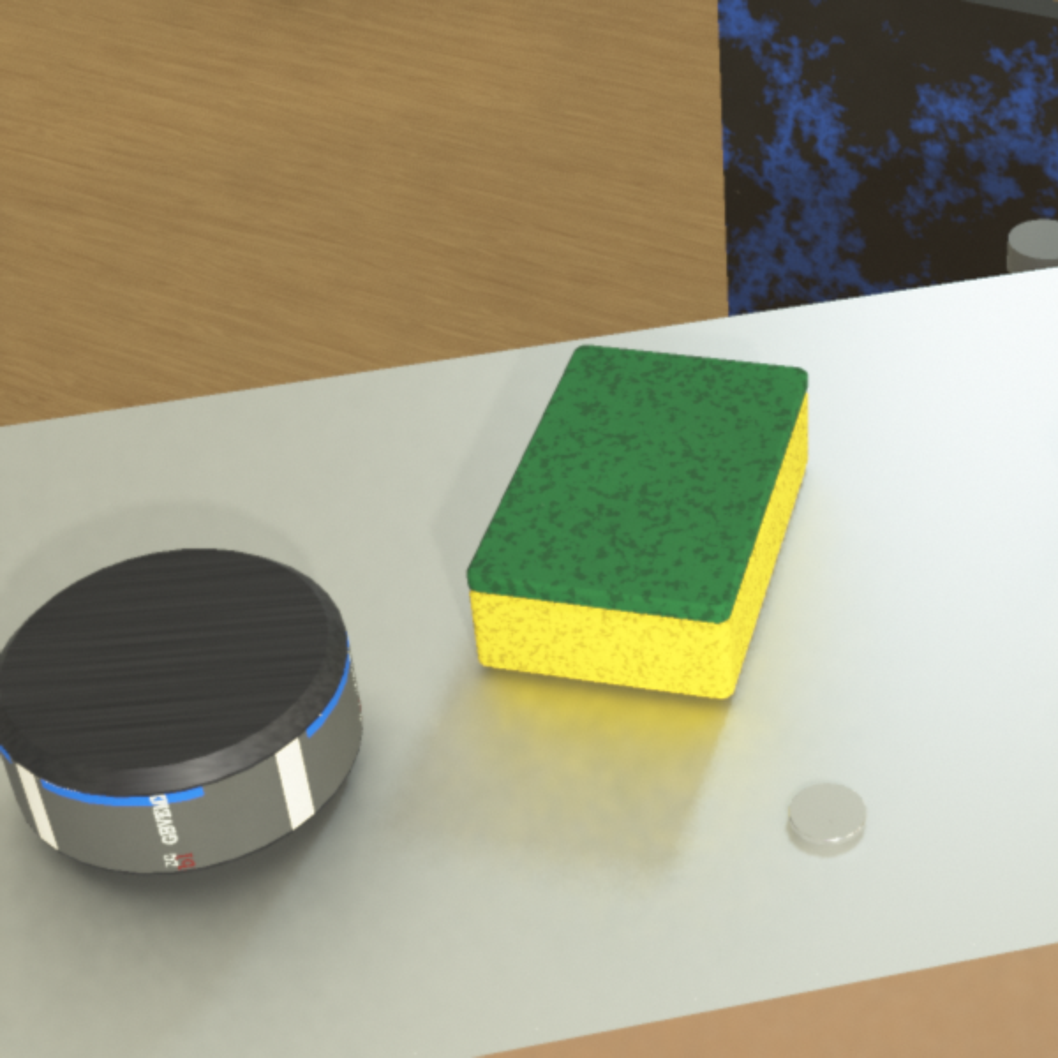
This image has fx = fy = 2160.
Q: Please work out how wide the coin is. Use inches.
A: Approximately 0.7 inches.
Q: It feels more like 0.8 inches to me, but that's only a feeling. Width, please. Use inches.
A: Approximately 0.7 inches.
